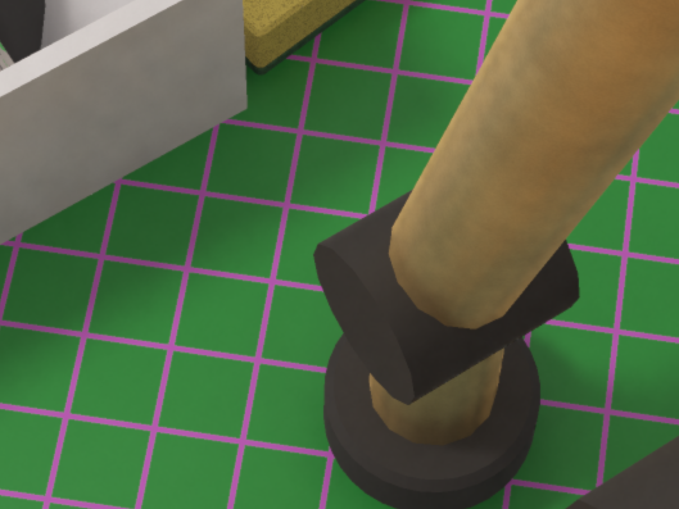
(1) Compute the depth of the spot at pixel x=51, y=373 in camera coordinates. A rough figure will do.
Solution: about 42 in
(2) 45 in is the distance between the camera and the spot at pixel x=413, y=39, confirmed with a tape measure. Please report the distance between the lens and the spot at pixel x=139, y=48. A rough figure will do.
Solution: about 40 in
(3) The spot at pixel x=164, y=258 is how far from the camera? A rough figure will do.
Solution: about 43 in
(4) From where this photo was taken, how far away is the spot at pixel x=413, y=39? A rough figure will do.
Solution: 45 in
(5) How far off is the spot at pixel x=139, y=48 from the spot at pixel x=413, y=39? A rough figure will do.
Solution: about 7 in
